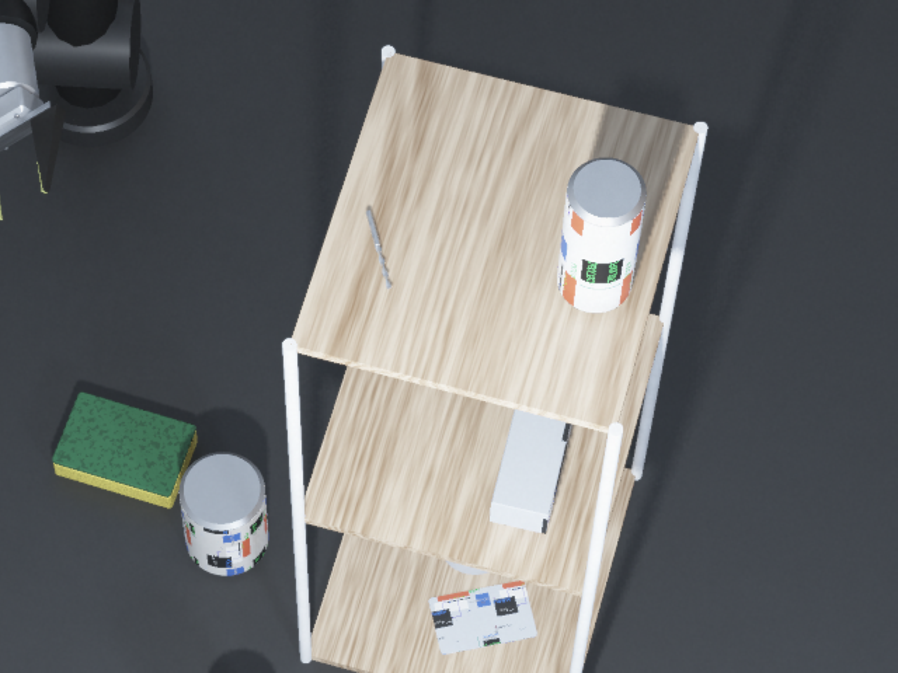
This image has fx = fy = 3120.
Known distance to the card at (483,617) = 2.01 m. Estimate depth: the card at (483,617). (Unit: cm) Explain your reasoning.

Distance from the camera ≈ 201.0 cm (your figure)
So the depth is 201.0 cm.
